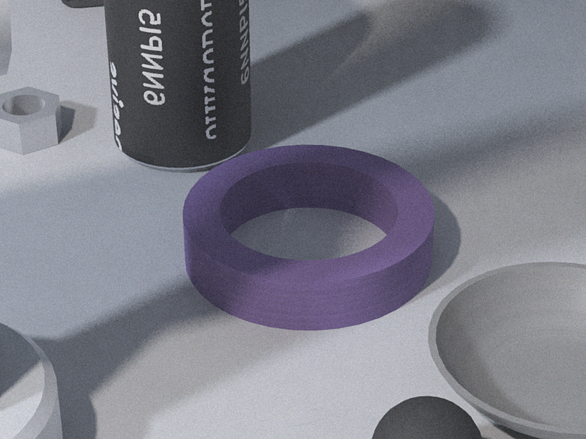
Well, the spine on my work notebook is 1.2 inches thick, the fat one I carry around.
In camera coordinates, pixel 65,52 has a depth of 33.8 inches.
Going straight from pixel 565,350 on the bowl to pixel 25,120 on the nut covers 11.2 inches.
